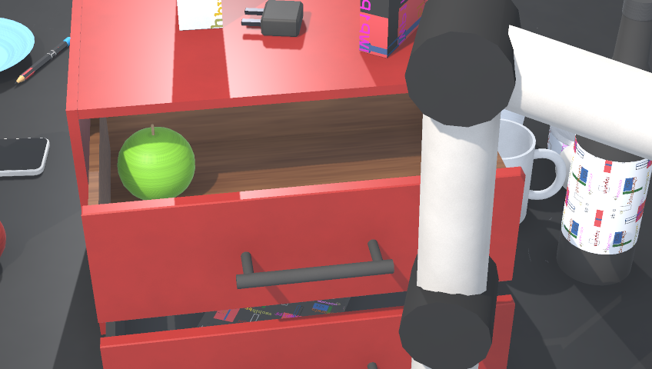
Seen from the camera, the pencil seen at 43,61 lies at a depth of 1.471 m.
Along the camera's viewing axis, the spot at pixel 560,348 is 1.043 m out.
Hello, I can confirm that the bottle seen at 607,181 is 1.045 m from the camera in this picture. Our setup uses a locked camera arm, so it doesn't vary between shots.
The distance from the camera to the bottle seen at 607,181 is 1.045 m.
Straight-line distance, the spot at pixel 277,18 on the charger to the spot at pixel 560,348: 0.406 m.
